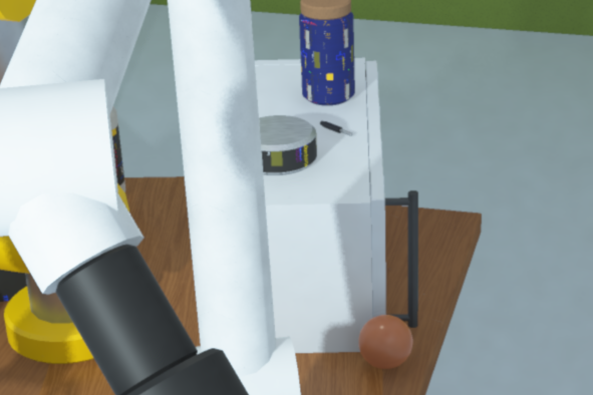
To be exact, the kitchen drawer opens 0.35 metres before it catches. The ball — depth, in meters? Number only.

1.44

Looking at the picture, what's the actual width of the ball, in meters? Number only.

0.05

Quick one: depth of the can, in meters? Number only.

1.46

